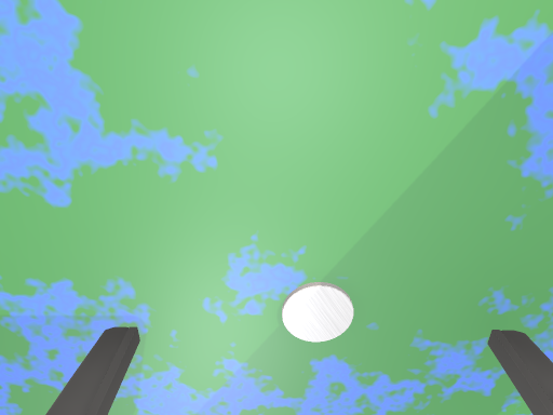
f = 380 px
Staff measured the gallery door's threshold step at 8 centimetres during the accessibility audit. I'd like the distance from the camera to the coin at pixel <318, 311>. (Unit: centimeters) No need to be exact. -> 11 centimetres
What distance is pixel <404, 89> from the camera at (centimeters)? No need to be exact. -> 8 centimetres
